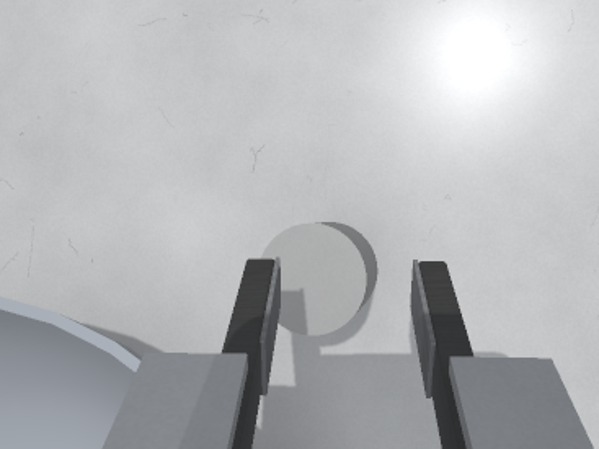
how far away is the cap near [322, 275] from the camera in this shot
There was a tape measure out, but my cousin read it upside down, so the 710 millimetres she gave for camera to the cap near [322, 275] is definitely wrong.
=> Approx. 176 millimetres
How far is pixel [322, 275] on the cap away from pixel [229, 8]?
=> Approx. 95 millimetres
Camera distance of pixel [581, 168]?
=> Approx. 188 millimetres
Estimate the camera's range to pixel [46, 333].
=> Approx. 188 millimetres
